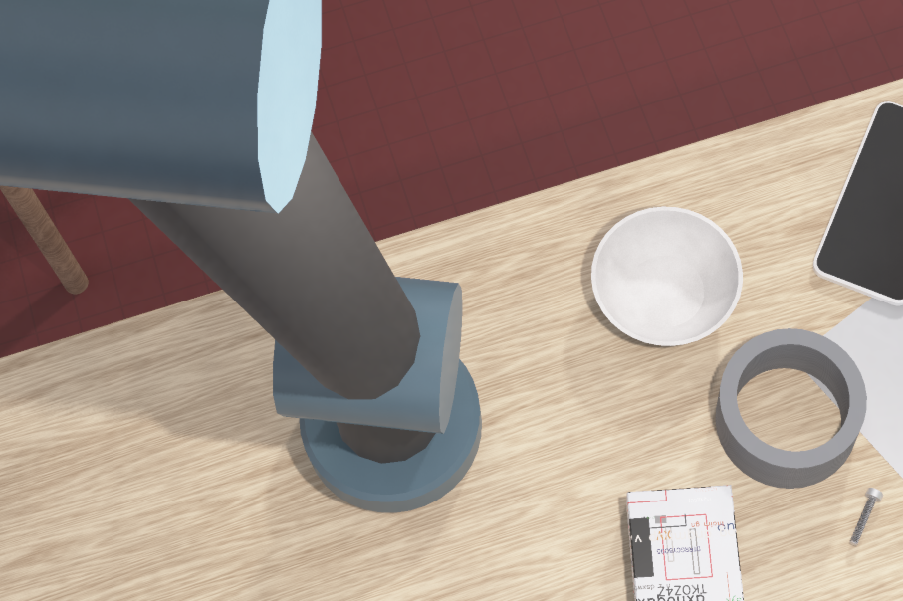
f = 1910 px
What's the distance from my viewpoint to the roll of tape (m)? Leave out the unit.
1.32
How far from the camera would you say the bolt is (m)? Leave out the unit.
1.29
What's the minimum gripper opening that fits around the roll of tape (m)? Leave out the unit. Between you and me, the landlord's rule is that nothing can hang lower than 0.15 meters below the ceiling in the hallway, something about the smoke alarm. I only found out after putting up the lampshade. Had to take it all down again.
0.1
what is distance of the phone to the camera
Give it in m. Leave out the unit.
1.38
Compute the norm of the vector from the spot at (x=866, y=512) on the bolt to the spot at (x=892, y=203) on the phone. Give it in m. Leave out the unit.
0.23
